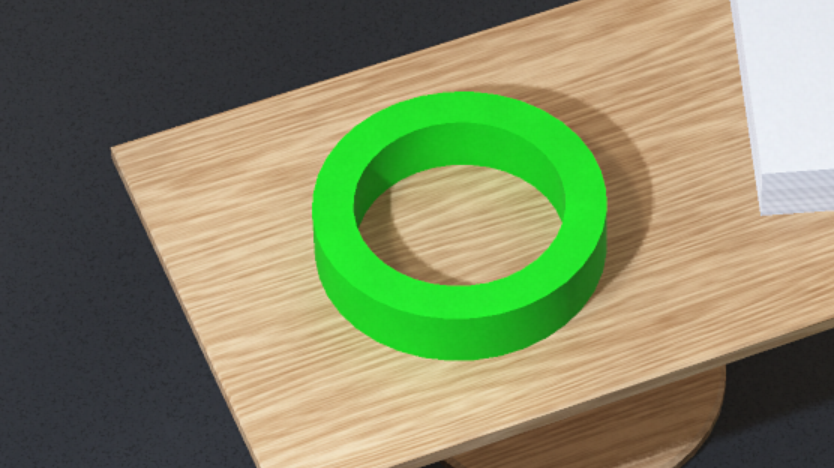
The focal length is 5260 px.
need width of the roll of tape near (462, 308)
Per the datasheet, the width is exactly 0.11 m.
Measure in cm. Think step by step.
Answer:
Actual size ≈ 11.0 cm, as given
No estimate is needed, so the answer is 11.0 cm.
